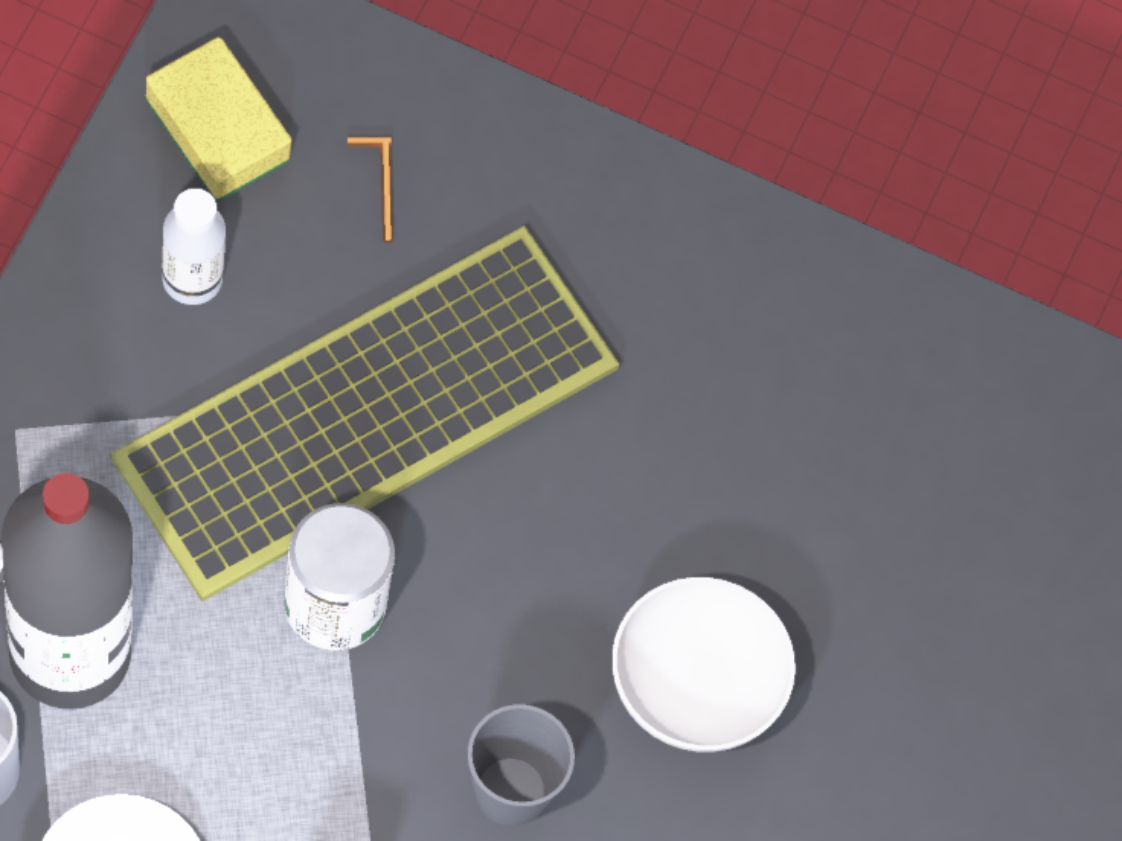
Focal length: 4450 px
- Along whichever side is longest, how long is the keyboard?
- 0.36 meters
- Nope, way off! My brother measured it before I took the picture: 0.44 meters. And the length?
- 0.44 meters
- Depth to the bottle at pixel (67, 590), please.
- 3.65 meters
